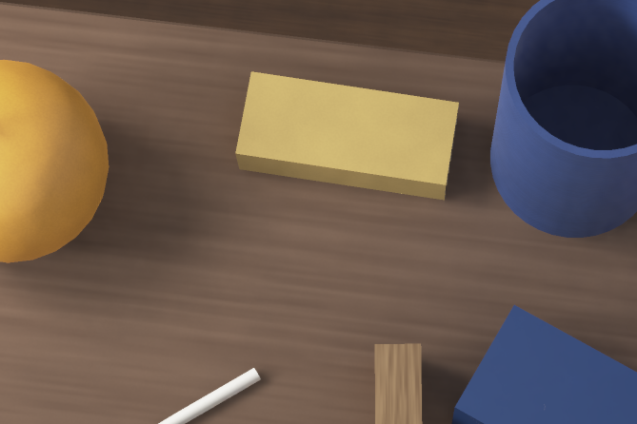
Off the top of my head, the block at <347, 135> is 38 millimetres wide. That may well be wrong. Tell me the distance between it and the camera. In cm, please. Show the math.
Physical size ≈ 4.0 cm
Endpoints: (339, 184), (353, 86)
Apparent size = sqrt((353 - 339)^2 + (184 - 86)^2) = 99 px
Focal length ≈ 1660 px
Depth = focal length * physical size / apparent size = 1660 * 4.0 / 99 = 67.1 cm
